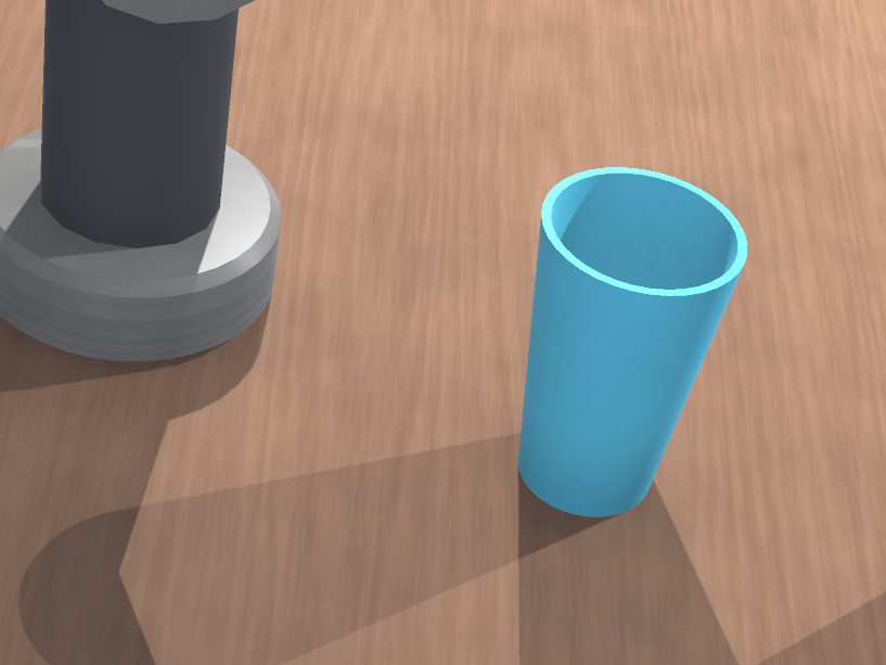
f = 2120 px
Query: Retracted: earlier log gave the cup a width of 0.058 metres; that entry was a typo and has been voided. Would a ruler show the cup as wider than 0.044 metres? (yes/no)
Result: yes
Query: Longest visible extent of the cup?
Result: approximately 0.113 metres
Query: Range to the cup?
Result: approximately 0.642 metres
